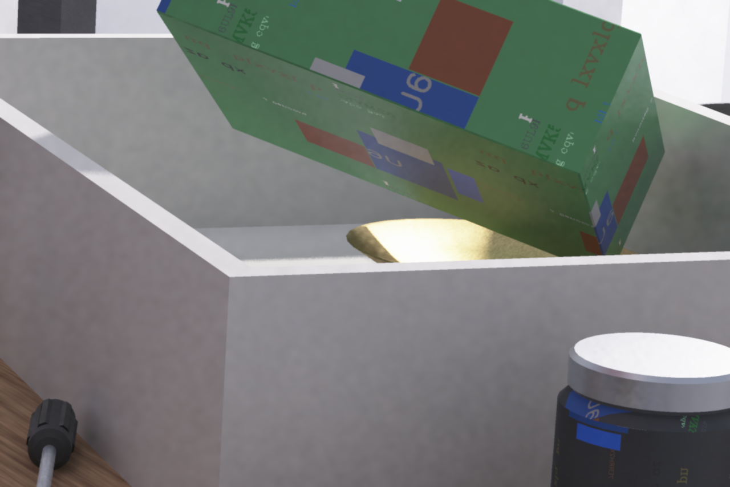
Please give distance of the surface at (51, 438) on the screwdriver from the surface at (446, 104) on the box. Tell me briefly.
About 280 mm apart.
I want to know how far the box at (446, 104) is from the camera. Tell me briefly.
1426 mm from the camera.
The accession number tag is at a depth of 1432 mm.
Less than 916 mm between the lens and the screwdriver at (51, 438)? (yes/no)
no
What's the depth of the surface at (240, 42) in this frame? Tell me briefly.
Roughly 1452 mm.
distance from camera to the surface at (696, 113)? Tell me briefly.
Depth: 1582 mm.
